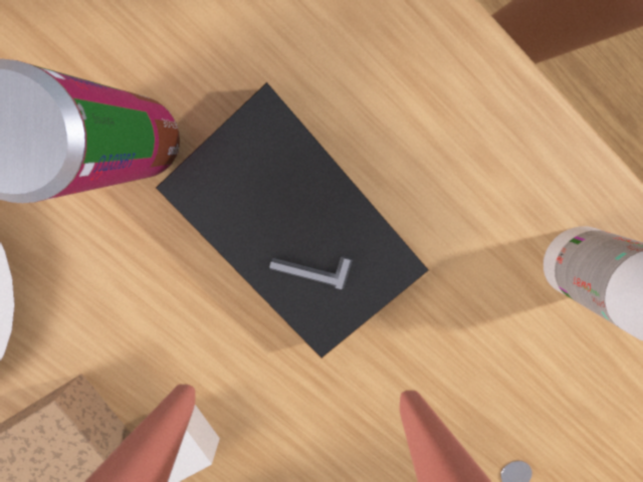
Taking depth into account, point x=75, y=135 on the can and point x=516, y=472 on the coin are 38.7cm apart.
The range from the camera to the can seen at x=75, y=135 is 16.5cm.
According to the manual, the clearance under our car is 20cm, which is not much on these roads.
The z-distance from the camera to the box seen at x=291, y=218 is 27.6cm.
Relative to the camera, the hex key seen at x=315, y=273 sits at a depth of 27.7cm.
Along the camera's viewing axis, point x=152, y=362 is 32.9cm out.
